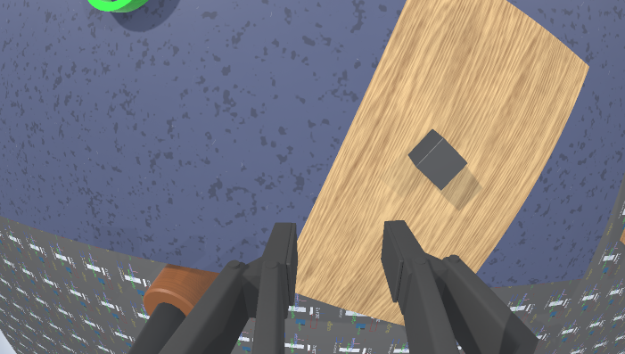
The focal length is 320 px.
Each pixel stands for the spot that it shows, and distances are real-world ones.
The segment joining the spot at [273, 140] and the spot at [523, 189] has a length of 267 mm.
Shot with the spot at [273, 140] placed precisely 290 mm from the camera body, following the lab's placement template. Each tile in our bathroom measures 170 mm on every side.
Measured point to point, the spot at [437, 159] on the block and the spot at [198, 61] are 230 mm apart.
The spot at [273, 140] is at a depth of 290 mm.
